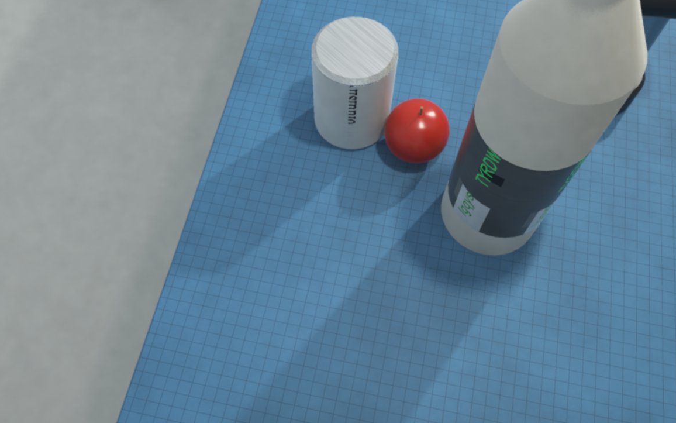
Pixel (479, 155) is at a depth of 47 centimeters.
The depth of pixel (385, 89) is 56 centimeters.
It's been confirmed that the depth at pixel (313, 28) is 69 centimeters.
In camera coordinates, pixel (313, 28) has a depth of 69 centimeters.
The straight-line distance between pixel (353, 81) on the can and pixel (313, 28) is 19 centimeters.
